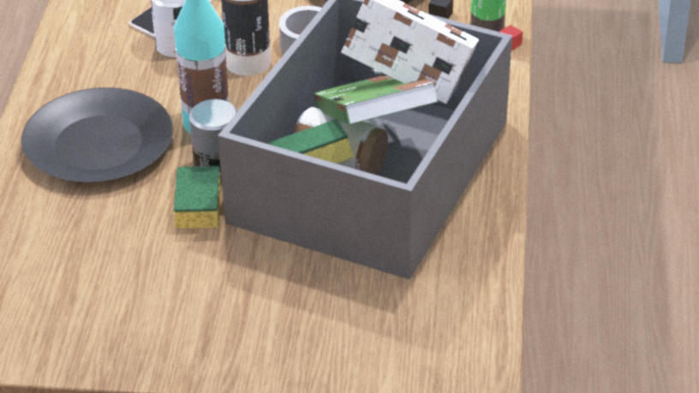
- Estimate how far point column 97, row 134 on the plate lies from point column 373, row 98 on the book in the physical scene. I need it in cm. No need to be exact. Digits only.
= 50
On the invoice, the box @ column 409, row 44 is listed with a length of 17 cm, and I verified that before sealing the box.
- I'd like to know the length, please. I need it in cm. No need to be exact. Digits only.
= 17
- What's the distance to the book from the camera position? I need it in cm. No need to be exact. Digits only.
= 238
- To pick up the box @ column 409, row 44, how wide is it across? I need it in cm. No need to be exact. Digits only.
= 10
